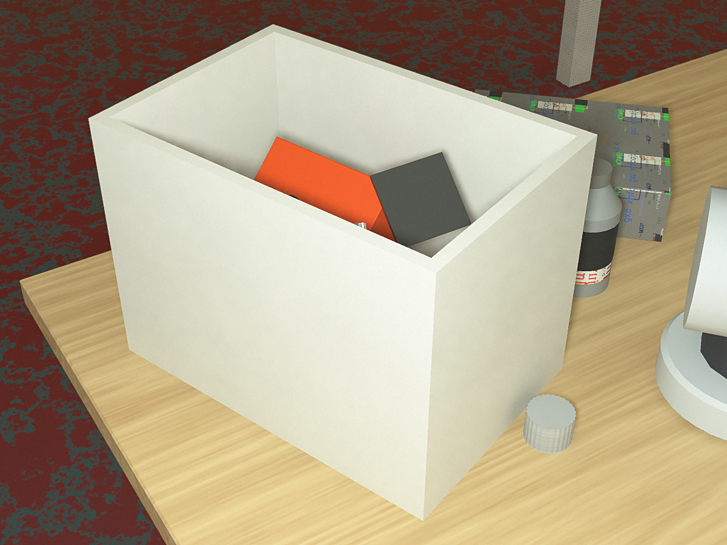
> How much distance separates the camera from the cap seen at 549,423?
79.8 cm
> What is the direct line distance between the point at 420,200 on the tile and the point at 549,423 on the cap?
19.3 cm
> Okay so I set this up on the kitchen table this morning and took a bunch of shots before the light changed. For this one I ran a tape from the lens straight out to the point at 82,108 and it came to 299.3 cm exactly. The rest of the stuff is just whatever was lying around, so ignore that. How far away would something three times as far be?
897.9 cm
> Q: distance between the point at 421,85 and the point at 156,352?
30.2 cm
